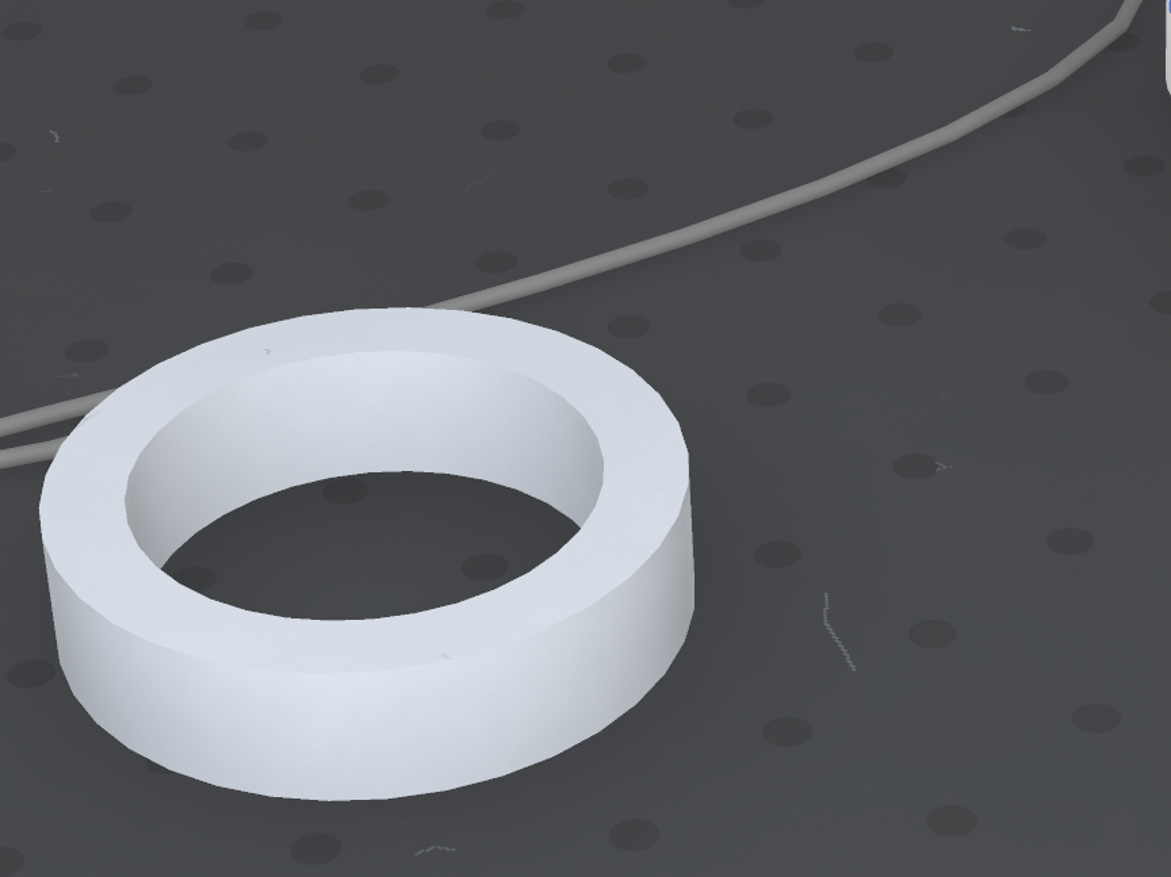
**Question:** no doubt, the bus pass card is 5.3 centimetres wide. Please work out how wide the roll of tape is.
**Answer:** Probably around 10 centimetres.

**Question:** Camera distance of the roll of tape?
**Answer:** Somewhere near 70 centimetres.

